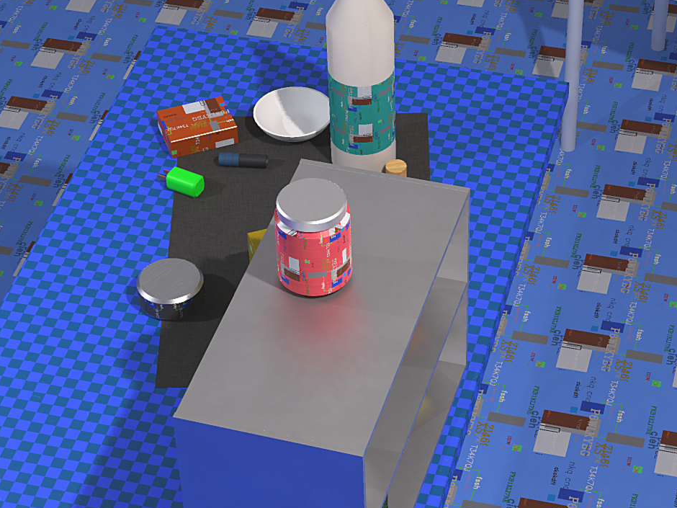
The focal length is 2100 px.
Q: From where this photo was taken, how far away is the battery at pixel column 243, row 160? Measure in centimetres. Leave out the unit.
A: 284
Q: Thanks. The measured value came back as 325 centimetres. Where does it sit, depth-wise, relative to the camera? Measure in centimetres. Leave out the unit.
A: 325
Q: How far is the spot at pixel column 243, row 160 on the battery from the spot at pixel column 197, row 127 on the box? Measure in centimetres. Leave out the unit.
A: 10
